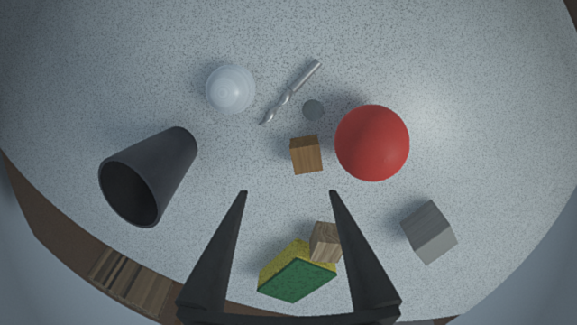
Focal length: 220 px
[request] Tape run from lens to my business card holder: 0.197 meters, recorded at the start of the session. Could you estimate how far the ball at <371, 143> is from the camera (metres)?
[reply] 0.145
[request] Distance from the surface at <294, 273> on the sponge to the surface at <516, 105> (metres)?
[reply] 0.391
